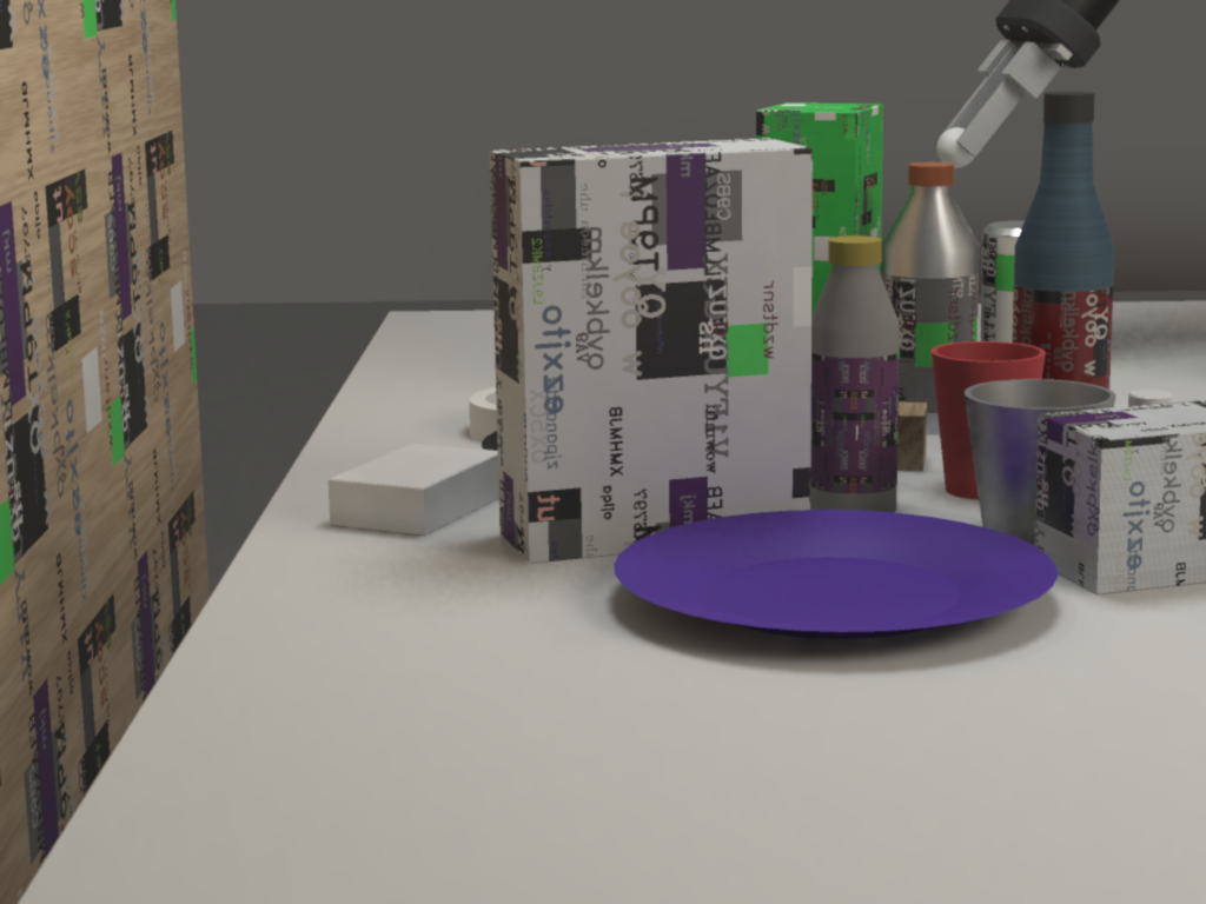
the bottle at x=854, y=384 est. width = 0.05 metres.
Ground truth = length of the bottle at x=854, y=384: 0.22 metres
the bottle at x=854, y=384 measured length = 0.22 metres.
